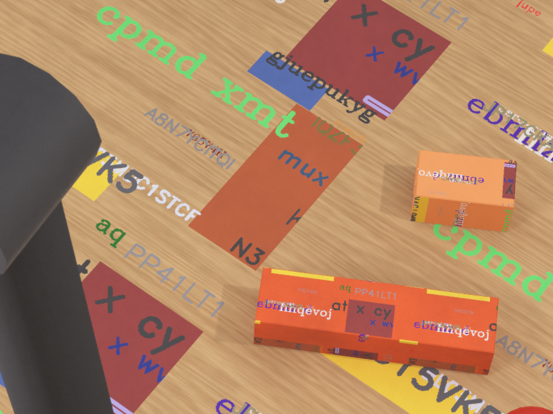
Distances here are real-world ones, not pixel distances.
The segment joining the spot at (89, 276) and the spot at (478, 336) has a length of 30.8 centimetres.
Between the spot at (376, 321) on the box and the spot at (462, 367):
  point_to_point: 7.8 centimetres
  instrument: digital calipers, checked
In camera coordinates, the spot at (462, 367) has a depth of 148.8 centimetres.
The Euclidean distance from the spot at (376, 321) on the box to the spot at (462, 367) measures 7.8 centimetres.
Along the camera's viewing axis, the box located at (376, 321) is 147 centimetres out.
